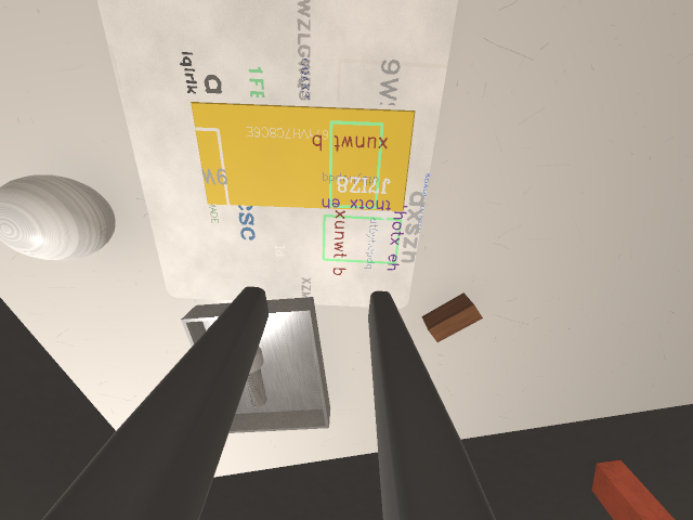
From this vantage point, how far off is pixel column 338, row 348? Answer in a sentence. The range from the camera to pixel column 338, row 348 is 27.2 cm.
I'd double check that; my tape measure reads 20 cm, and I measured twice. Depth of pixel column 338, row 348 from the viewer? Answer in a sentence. Pixel column 338, row 348 sits 20 cm from the camera.
